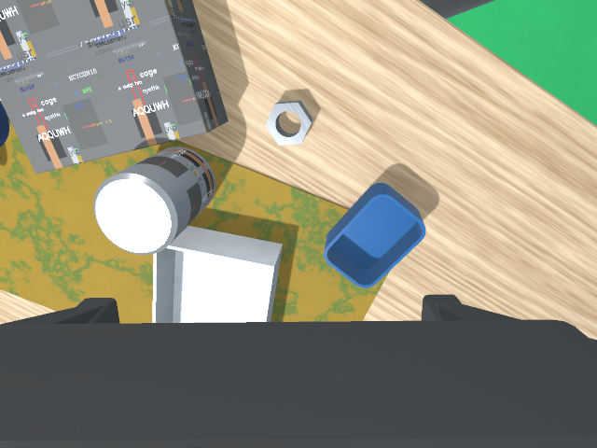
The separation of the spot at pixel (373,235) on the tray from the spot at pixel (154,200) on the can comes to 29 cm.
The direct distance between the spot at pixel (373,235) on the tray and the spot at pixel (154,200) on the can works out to 29 cm.
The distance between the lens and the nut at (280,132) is 51 cm.
